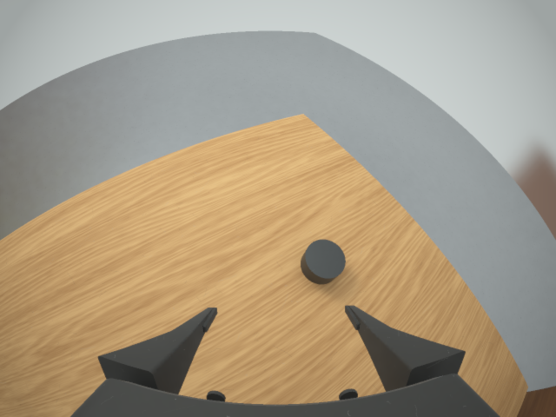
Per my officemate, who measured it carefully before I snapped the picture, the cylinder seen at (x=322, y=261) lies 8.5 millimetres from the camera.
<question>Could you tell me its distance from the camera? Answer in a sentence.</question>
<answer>Roughly 244 millimetres. The 8.5 millimetres figure must have the wrong number or unit.</answer>
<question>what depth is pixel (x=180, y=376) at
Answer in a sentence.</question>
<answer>Its depth is about 68 millimetres.</answer>
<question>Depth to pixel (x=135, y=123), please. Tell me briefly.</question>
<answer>Maybe 1699 millimetres.</answer>
